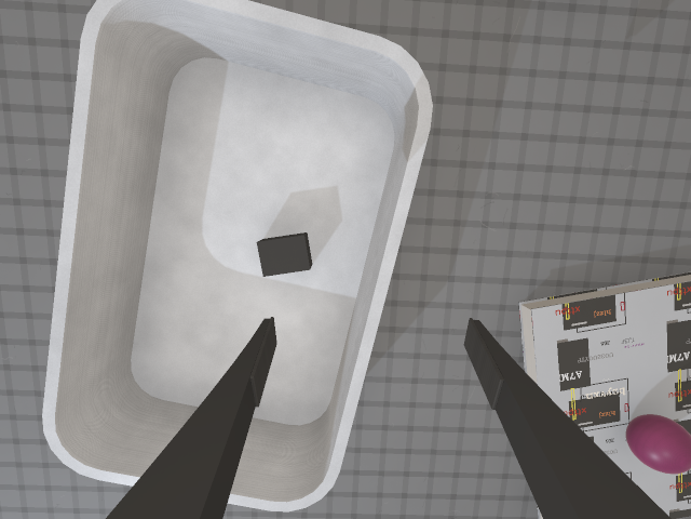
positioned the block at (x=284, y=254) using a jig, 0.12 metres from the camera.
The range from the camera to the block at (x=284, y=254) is 0.12 metres.
